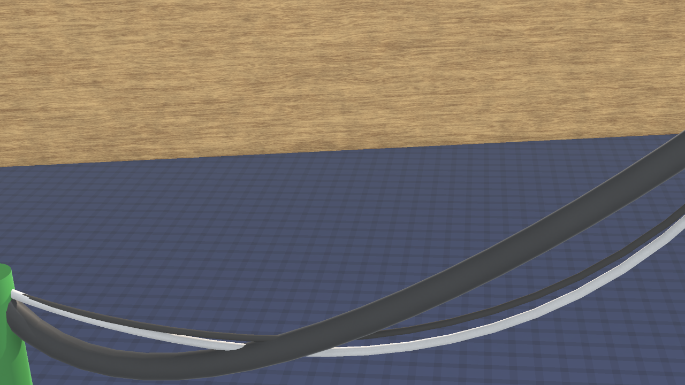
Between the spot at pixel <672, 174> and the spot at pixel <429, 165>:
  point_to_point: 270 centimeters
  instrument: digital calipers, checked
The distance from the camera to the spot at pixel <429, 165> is 303.3 centimeters.
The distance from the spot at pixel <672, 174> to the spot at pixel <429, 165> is 270 centimeters.
